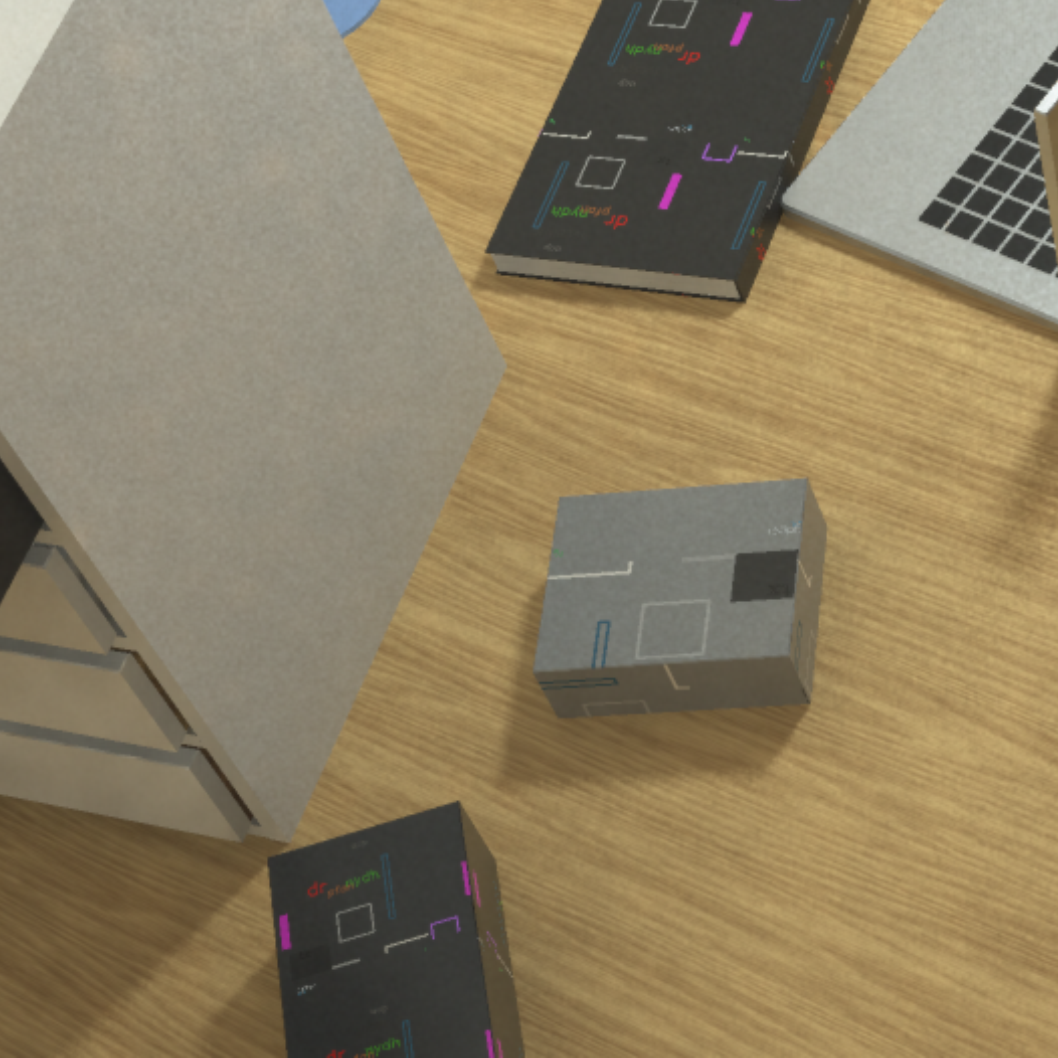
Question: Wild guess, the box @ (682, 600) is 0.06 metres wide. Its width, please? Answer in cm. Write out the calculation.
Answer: Distance from the camera ≈ 183.3 cm
Edge pixels: (544, 606), (819, 590)
Span in pixels = √((819 - 544)² + (606 - 590)²) = 275 px
Focal length ≈ 3500 px
Physical span = distance from the camera · span in pixels / focal length = 183.3 · 275 / 3500 = 14.4 cm
